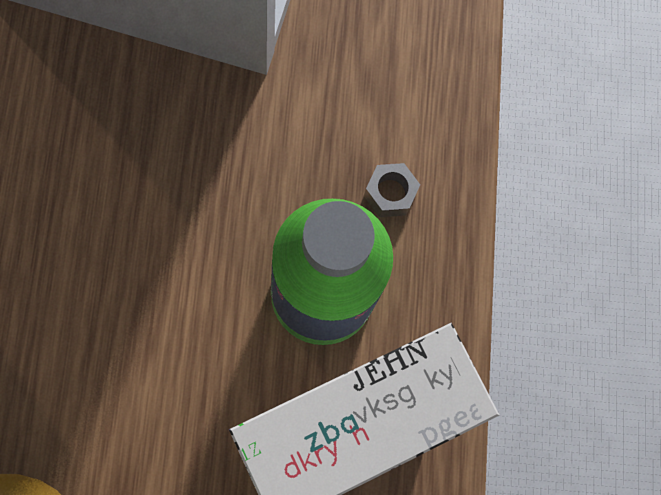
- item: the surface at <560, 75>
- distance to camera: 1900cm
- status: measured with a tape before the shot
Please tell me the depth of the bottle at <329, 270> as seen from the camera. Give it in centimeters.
41.6cm
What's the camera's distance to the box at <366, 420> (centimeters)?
35.1cm
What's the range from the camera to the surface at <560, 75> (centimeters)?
It looks closer to 151cm, so I'd double-check that 1900cm.
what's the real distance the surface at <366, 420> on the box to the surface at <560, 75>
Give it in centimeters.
124.9cm
